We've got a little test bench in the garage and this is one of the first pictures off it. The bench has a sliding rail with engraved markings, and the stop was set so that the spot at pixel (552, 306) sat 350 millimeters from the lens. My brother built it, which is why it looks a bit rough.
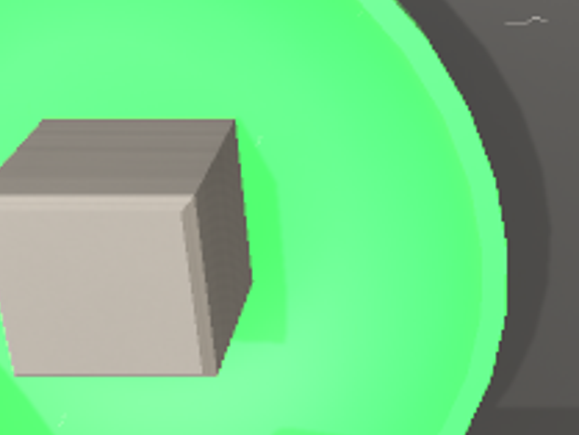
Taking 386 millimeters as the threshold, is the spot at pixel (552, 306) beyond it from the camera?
No
